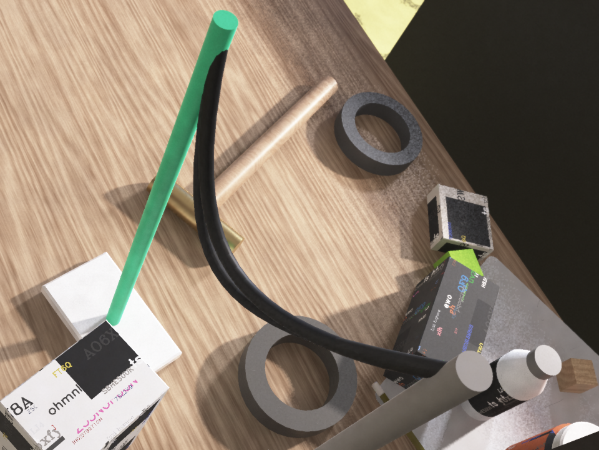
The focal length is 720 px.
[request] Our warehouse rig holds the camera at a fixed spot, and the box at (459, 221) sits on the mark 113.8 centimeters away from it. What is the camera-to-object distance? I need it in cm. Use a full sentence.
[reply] The distance from the camera to the box at (459, 221) is 113.8 centimeters.
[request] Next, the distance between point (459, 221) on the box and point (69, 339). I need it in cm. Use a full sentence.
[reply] The distance from point (459, 221) on the box to point (69, 339) is 61 centimeters.
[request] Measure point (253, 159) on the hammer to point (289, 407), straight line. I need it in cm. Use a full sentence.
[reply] Going straight from point (253, 159) on the hammer to point (289, 407) covers 36.7 centimeters.
